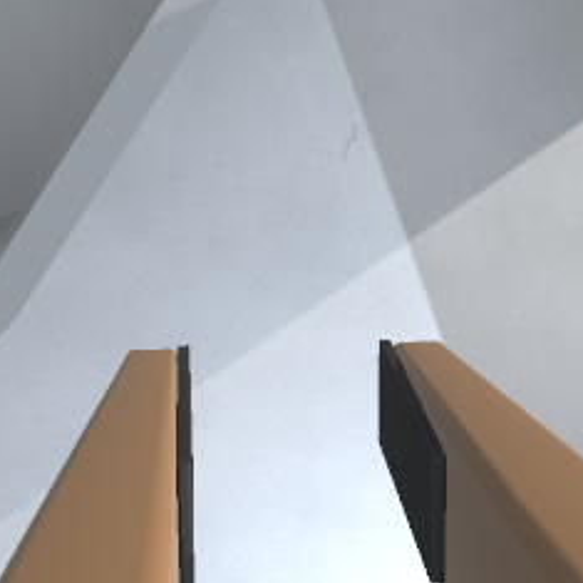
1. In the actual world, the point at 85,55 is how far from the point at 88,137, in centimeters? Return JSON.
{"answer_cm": 5.7}
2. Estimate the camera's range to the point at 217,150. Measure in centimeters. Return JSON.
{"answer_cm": 23.4}
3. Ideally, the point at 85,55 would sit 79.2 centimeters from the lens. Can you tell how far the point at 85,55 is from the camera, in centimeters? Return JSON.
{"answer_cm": 22.2}
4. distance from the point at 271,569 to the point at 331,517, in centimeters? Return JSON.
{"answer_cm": 1.8}
